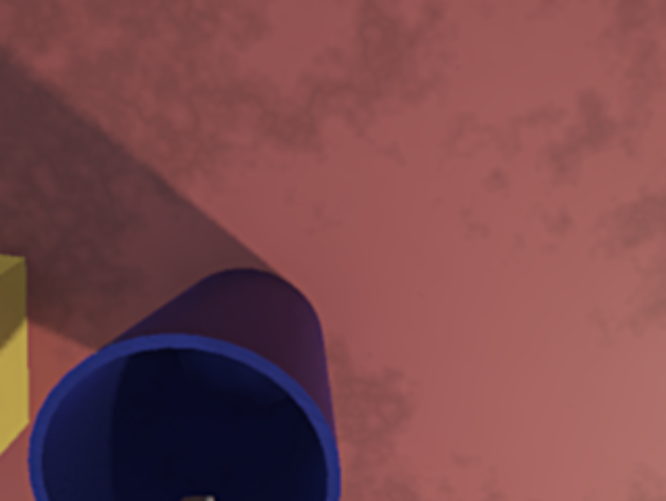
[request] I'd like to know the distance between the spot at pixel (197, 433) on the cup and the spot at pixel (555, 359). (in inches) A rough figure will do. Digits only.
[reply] 5
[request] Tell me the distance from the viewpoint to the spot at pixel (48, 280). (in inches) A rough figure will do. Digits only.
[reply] 10
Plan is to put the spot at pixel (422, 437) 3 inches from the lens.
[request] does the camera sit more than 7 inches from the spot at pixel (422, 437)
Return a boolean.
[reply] True
